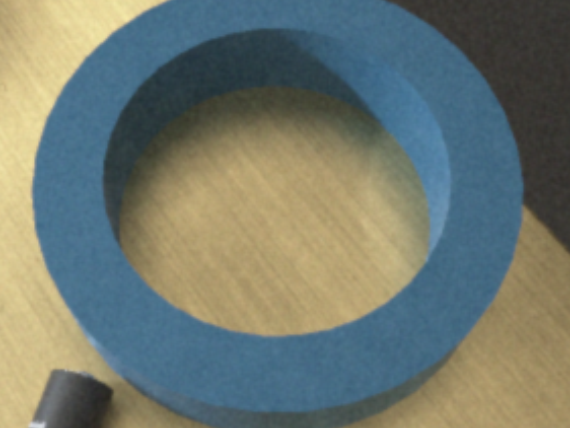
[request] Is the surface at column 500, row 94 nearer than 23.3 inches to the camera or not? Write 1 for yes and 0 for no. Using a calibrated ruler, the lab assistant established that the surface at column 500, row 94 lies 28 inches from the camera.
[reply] 0
